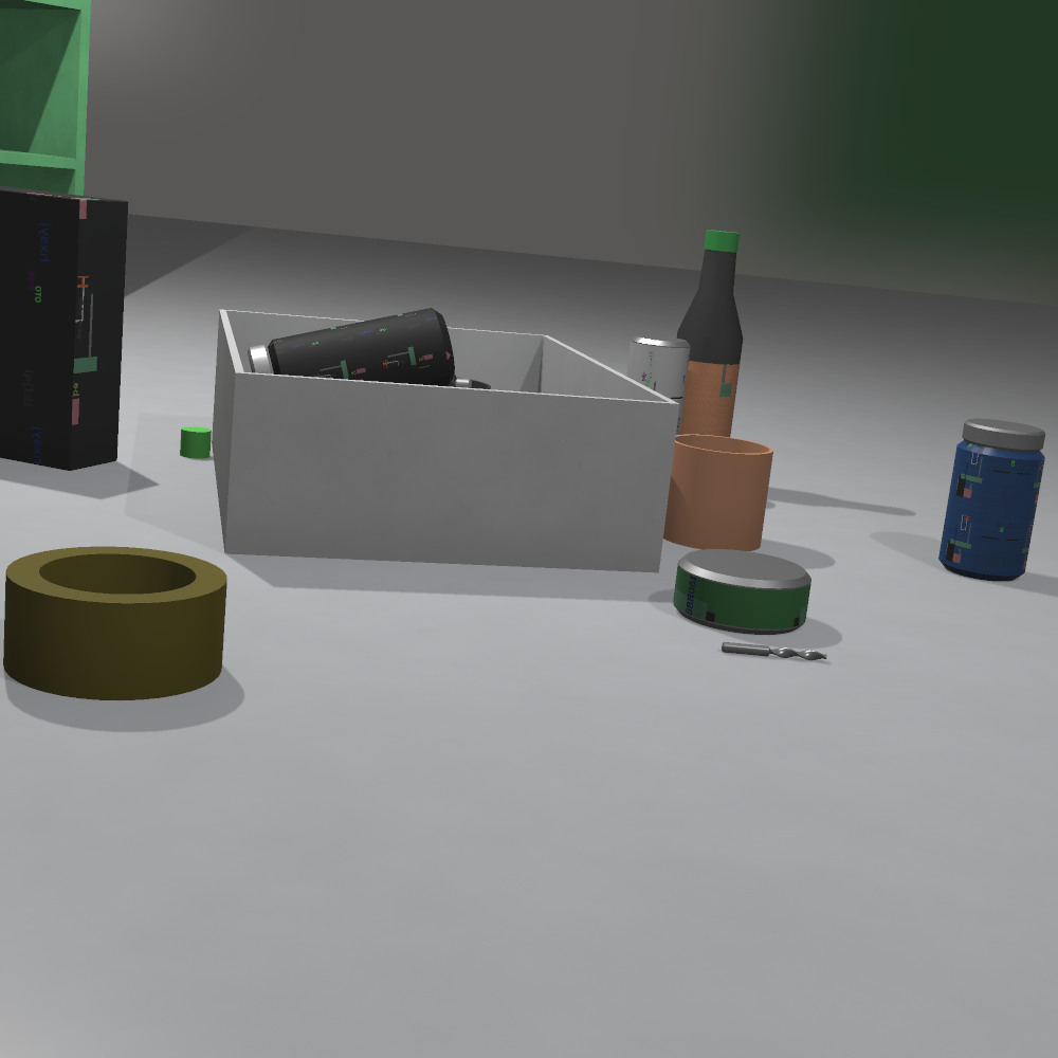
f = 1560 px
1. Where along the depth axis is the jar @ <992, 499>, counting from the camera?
115.7cm.
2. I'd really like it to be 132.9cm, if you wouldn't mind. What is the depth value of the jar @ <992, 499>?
115.7cm.
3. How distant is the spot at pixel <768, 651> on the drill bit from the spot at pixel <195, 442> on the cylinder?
60.5cm.
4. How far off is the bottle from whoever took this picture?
139.4cm.
